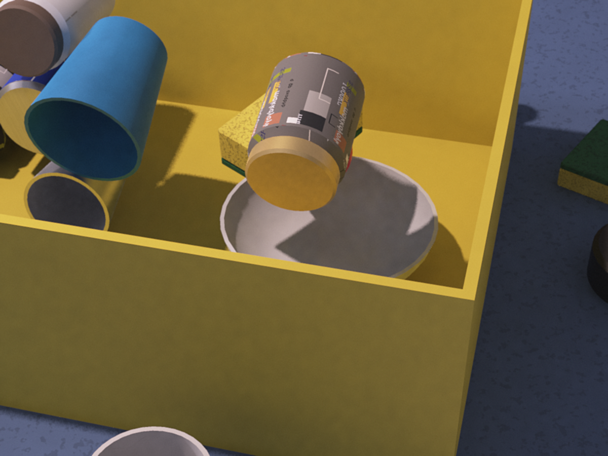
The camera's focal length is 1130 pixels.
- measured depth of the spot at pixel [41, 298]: 70.9 cm.
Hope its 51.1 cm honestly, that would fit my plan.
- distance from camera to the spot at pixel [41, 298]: 70.9 cm.
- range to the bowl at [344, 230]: 92.7 cm.
